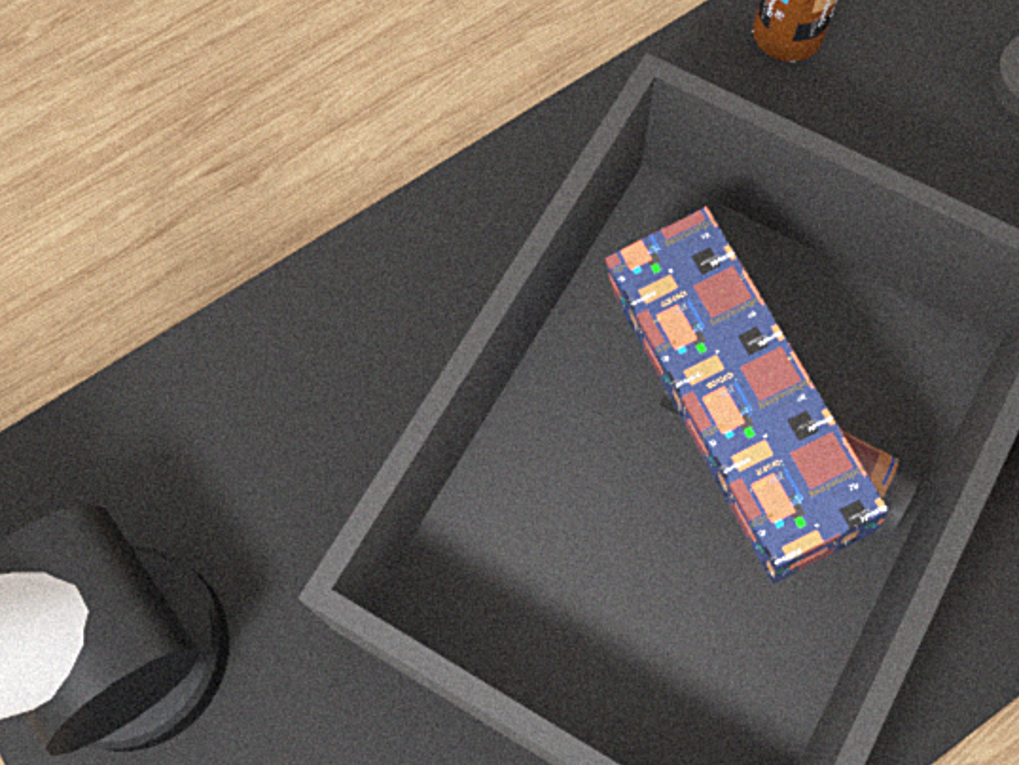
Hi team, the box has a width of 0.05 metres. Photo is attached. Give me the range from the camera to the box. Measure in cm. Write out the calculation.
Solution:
Actual size ≈ 5.0 cm, as given
Endpoints: (687, 424), (799, 362)
Apparent size = sqrt((799 - 687)^2 + (424 - 362)^2) = 128 px
Focal length ≈ 1280 px
Depth = focal length * actual size / apparent size = 1280 * 5.0 / 128 = 50.0 cm
